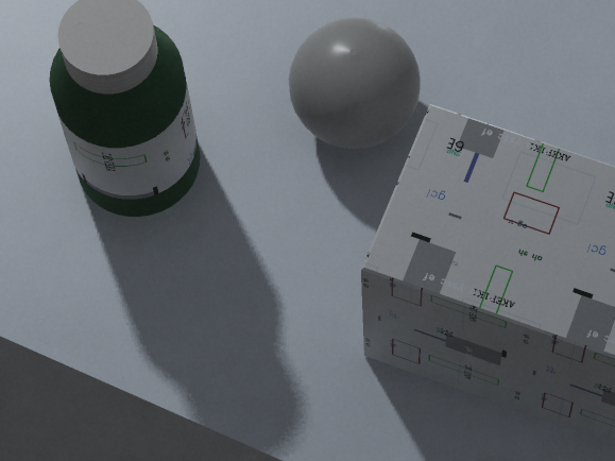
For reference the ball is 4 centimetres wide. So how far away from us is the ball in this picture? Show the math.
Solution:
Physical span = 4.0 cm (from the question)
Endpoints: (289, 82), (420, 82)
Apparent span = 420 - 289 = 131 px
Focal length ~ 2140 px
Distance = focal length * physical span / apparent span = 2140 * 4.0 / 131 = 65.3 cm
